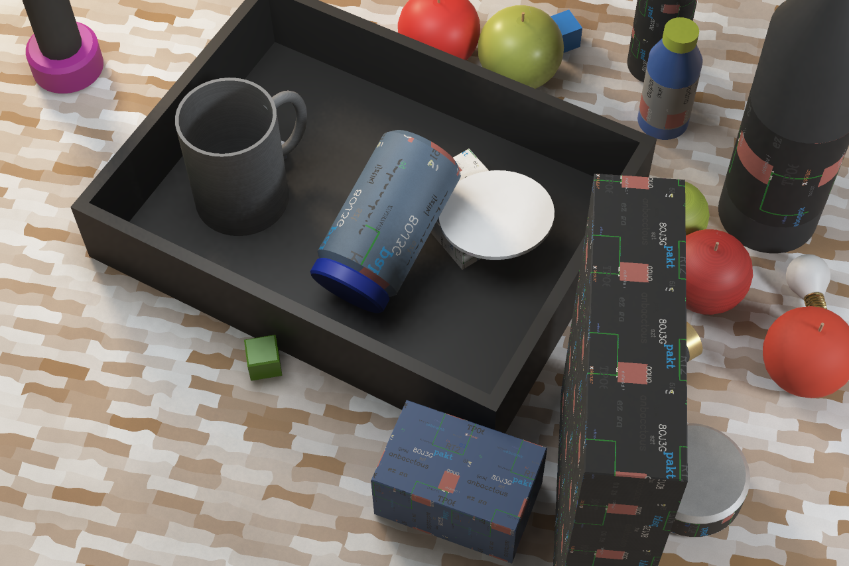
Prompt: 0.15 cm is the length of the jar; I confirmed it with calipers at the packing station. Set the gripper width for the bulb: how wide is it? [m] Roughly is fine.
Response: 0.03m.

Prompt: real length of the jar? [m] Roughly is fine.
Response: Roughly 0.15m. The 0.15 cm figure must have the wrong number or unit.

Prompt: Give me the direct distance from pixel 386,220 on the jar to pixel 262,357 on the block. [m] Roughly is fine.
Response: 0.15m.

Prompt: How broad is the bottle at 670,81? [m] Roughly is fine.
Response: 0.05m.

